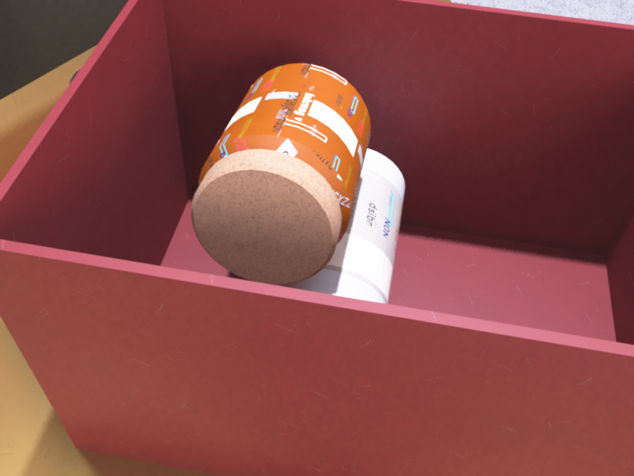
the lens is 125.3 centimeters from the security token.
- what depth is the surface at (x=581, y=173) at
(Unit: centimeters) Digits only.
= 40.8
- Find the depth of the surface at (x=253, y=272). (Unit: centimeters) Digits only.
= 30.1
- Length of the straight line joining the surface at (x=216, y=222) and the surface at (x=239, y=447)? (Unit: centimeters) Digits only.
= 11.1
